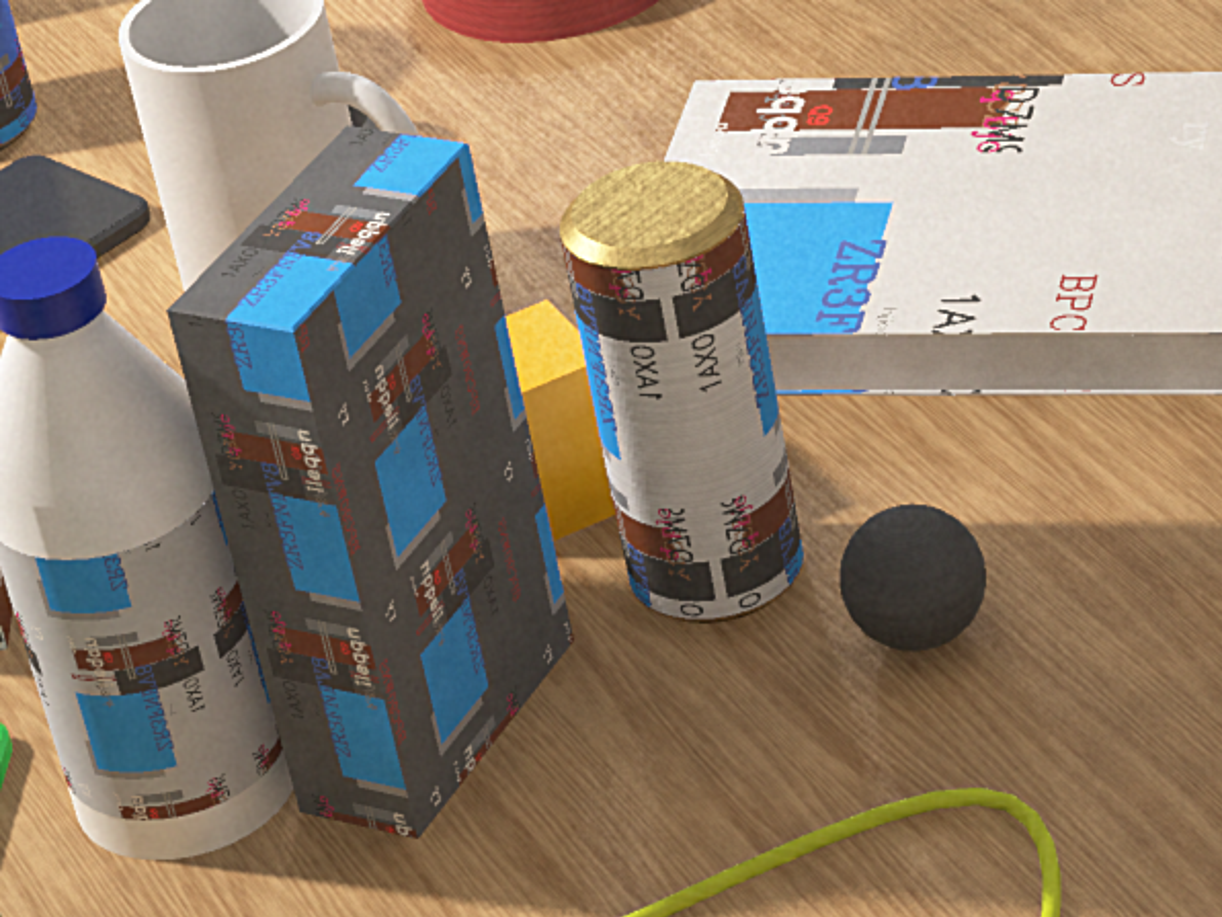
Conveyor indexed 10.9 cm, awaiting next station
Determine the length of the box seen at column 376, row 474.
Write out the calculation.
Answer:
Distance from the camera ≈ 122.8 cm
Opposite edges: (305, 168), (440, 806)
Apparent span = √((440 - 305)² + (806 - 168)²) = 652 px
Focal length ≈ 4410 px
Real span = distance from the camera · apparent span / focal length = 122.8 · 652 / 4410 = 18.2 cm
